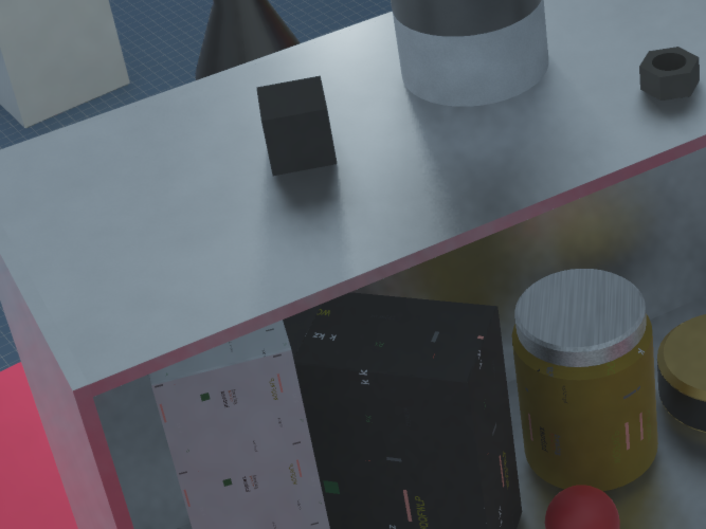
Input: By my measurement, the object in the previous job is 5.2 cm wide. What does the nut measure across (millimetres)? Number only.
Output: 28
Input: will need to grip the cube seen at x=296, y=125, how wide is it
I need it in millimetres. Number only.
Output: 31
